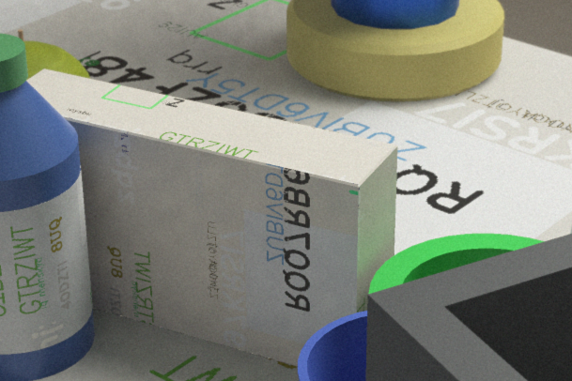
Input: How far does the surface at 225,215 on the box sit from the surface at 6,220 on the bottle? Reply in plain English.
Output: Straight-line distance, the surface at 6,220 on the bottle to the surface at 225,215 on the box: 9 centimeters.
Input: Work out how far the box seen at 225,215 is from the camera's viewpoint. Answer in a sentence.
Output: The range from the camera to the box seen at 225,215 is 63 centimeters.
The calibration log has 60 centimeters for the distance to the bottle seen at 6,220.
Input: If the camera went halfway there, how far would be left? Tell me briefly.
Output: That would be 30 centimeters.
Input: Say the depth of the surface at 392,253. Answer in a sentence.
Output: The z-distance from the camera to the surface at 392,253 is 64.2 centimeters.
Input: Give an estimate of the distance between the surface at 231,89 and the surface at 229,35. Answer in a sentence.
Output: From the surface at 231,89 to the surface at 229,35 it is 8 centimeters.
